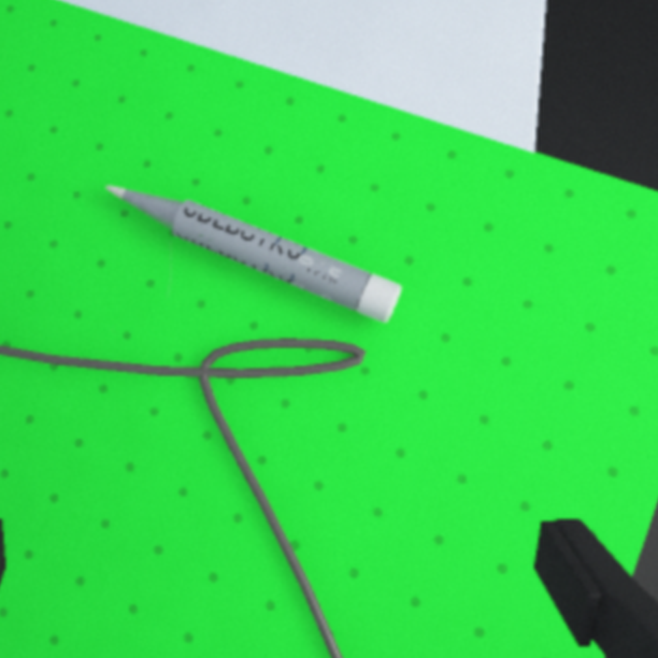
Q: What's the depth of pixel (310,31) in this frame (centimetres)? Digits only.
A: 37.3
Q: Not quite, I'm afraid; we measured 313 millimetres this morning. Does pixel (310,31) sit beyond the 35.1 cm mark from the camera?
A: no
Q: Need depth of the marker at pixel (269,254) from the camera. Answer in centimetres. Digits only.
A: 28.5
